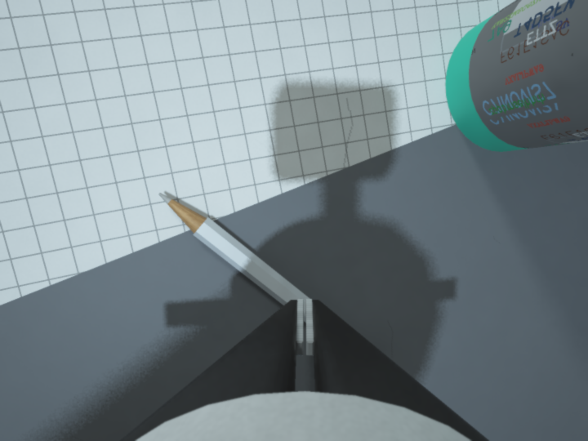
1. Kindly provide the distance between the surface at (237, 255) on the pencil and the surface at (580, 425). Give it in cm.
20 cm
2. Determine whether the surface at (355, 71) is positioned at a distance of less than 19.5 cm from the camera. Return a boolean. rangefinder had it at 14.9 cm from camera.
True
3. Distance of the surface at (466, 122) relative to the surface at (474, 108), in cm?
0.9 cm
